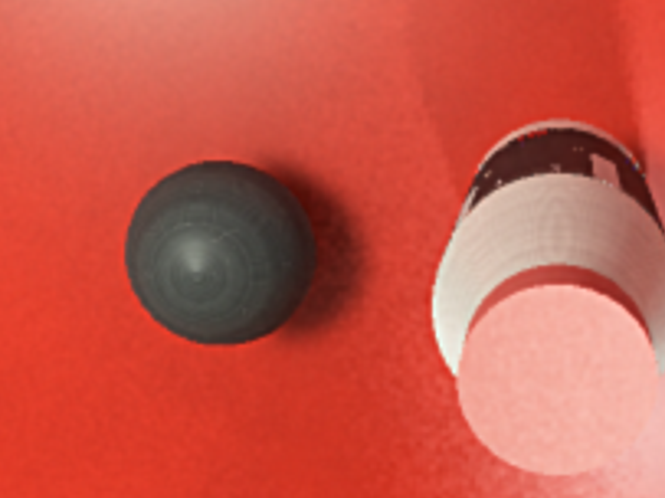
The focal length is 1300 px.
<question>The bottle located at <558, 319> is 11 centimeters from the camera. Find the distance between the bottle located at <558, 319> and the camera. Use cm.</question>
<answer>11</answer>
